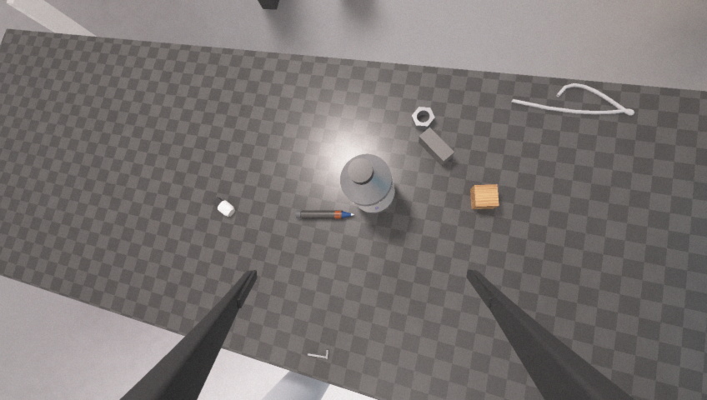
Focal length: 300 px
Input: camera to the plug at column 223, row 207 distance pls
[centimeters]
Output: Approx. 52.7 centimeters
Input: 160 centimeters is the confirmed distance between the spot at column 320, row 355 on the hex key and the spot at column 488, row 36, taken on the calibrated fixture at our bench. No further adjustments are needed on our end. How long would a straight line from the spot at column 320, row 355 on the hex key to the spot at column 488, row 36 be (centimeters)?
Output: 160 centimeters
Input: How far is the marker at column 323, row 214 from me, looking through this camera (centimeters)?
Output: Approx. 48.3 centimeters
